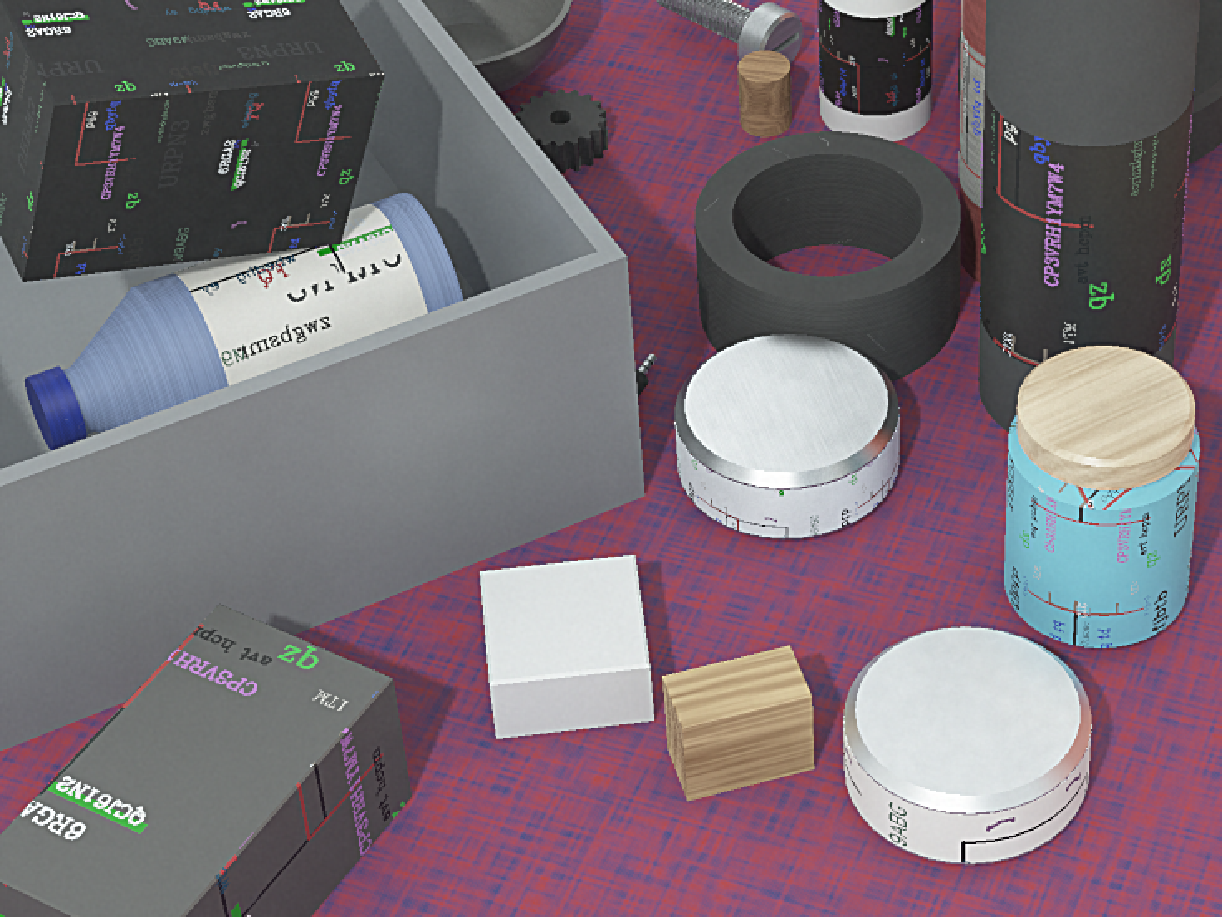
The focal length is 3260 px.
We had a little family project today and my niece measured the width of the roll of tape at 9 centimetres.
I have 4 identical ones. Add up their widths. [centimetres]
36
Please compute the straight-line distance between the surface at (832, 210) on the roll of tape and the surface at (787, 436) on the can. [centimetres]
13
